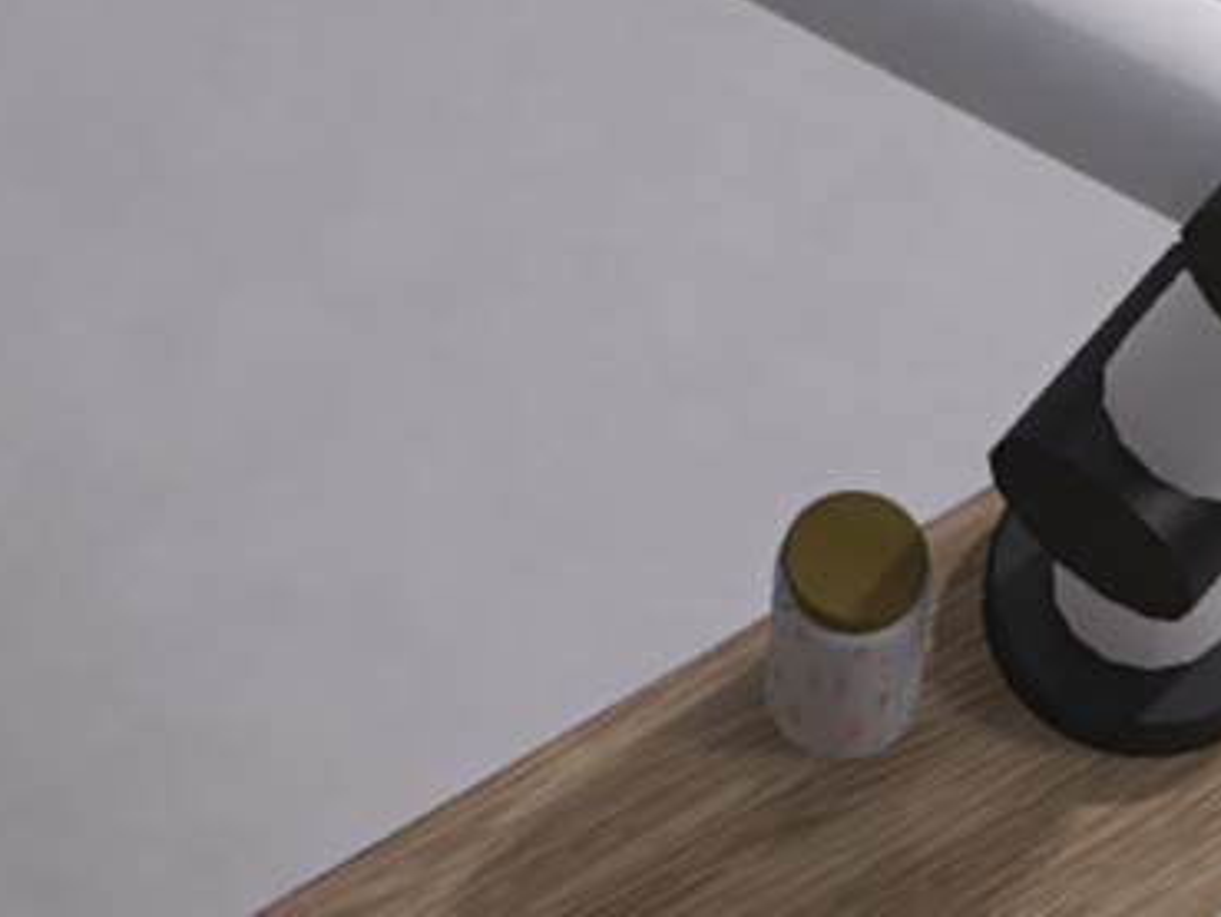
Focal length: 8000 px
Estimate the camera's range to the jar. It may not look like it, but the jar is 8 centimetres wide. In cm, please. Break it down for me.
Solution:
Real size ≈ 8.0 cm, as given
Opposite edges: (772, 615), (923, 632)
Size in pixels = √((923 - 772)² + (632 - 615)²) = 152 px
Distance = focal length · real size / size in pixels = 8000 · 8.0 / 152 = 421.1 cm
